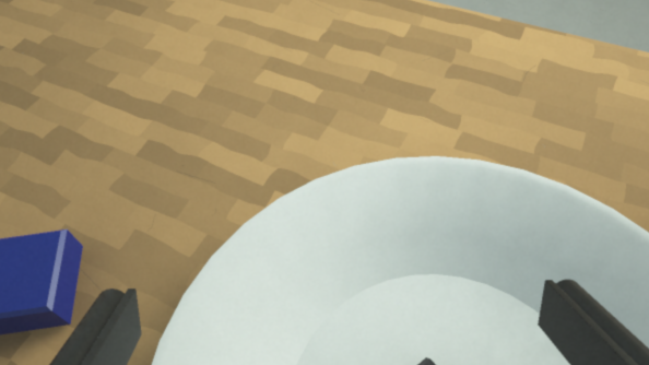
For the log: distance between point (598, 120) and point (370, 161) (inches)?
3.7 in

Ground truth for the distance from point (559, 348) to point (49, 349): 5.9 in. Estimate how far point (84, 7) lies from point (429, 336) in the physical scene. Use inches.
9.6 in

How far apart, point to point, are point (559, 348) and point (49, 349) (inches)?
5.9 in

